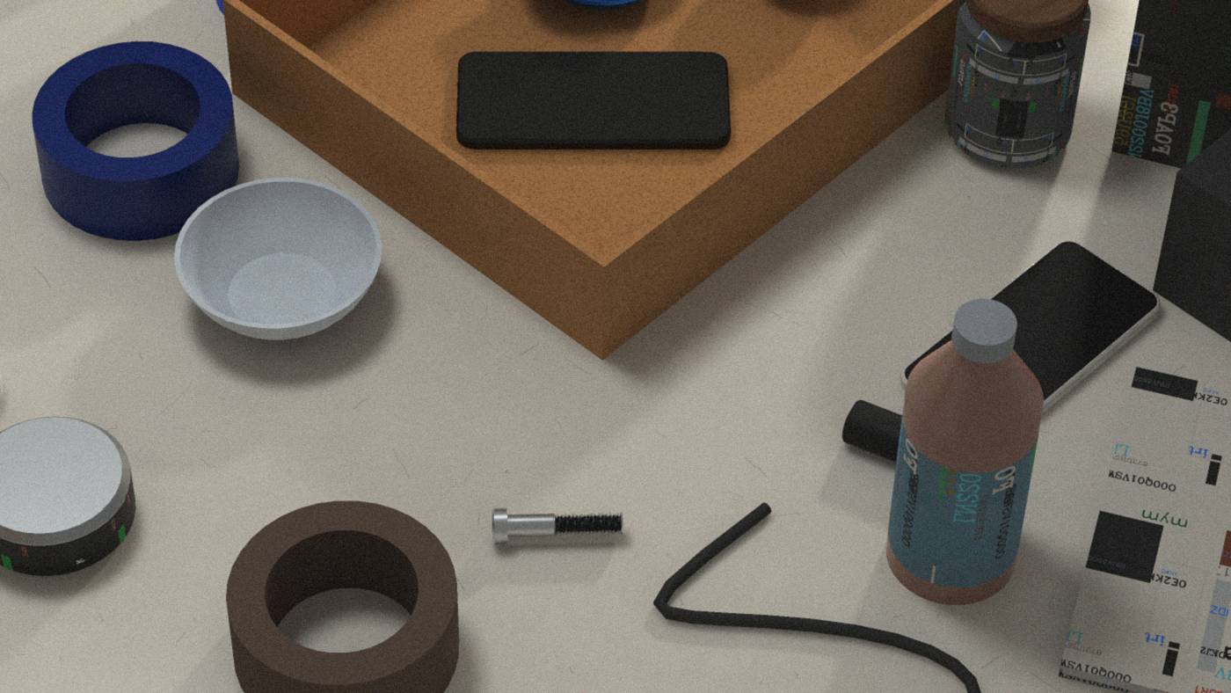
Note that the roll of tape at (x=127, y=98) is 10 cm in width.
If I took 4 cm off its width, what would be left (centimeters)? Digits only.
6
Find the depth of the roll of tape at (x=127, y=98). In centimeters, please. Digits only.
169
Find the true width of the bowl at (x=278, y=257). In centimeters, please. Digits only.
10
